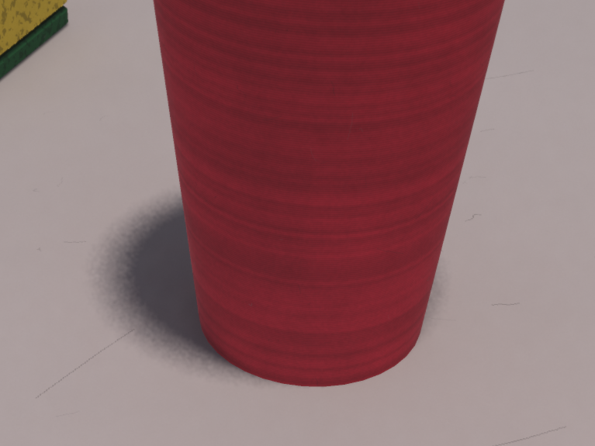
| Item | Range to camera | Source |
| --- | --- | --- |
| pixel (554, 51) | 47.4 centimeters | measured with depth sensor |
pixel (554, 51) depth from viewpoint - 47.4 centimeters
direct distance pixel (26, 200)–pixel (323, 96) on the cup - 14 centimeters
